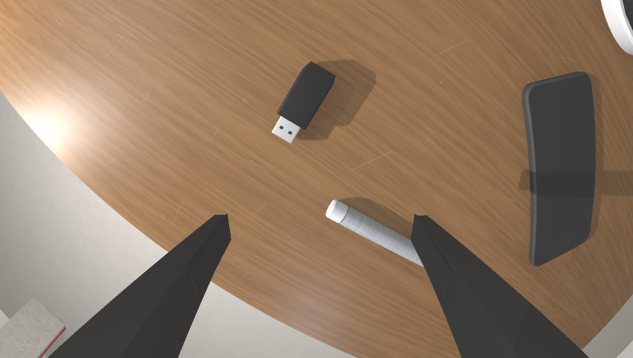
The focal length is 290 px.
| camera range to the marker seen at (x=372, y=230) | 182 millimetres. |
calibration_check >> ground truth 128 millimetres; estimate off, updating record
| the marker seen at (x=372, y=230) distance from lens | 128 millimetres. |
